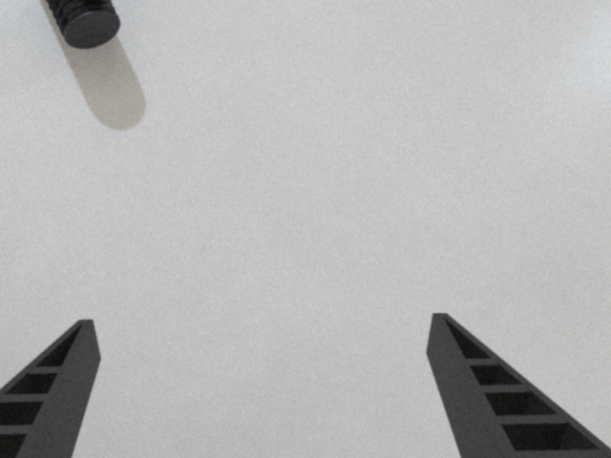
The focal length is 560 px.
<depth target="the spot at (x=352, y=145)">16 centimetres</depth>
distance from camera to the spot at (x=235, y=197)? about 14.7 centimetres
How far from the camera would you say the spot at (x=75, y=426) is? about 8.6 centimetres
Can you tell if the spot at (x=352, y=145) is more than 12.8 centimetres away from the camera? yes
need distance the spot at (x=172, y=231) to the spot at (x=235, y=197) about 1.9 centimetres
